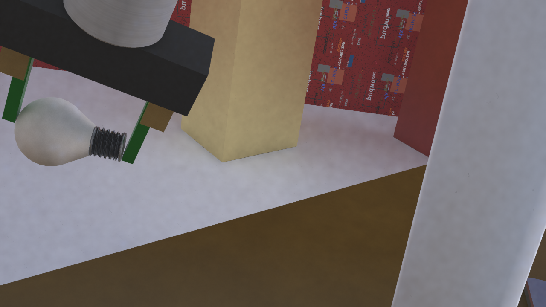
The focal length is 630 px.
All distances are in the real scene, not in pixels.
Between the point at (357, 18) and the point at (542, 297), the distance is 2235mm.
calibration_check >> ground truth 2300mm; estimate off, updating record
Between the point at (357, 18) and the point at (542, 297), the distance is 2300mm.
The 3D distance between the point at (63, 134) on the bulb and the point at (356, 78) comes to 2665mm.
